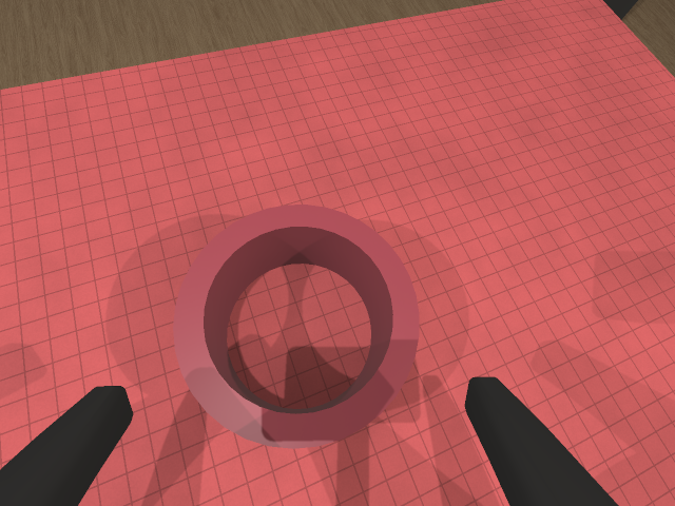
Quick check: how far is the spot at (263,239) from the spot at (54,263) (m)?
Going straight from the spot at (263,239) to the spot at (54,263) covers 0.121 m.

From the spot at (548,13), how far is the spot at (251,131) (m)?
Going straight from the spot at (548,13) to the spot at (251,131) covers 0.289 m.

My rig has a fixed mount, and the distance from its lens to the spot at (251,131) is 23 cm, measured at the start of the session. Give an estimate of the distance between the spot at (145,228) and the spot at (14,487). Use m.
A straight line from the spot at (145,228) to the spot at (14,487) would be 0.145 m long.

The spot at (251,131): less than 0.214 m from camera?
No

